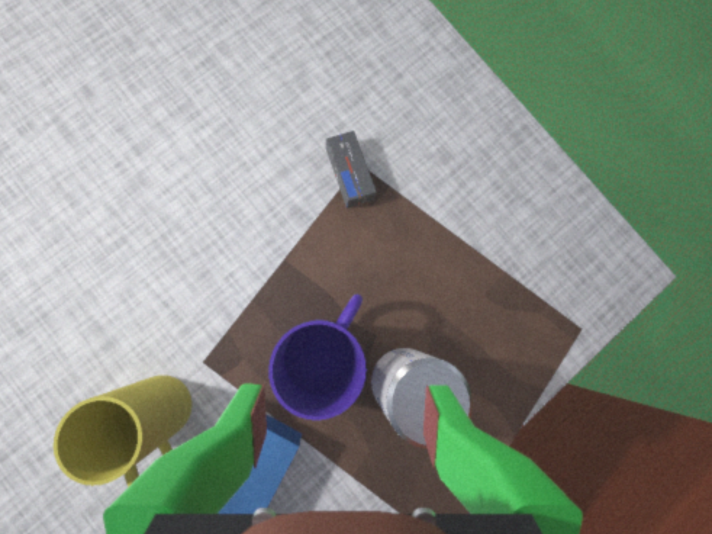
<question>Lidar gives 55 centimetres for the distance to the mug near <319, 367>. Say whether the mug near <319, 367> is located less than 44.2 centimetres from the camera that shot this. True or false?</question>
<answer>False.</answer>
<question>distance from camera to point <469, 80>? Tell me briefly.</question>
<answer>Depth: 64 centimetres.</answer>
